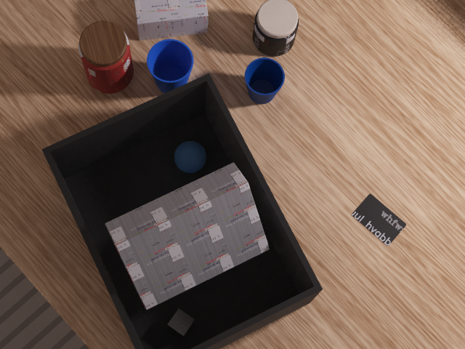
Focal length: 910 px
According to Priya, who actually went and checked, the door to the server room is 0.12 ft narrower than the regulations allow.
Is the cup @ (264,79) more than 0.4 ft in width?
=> No
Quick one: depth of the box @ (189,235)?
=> The distance from the camera to the box @ (189,235) is 4.6 ft.
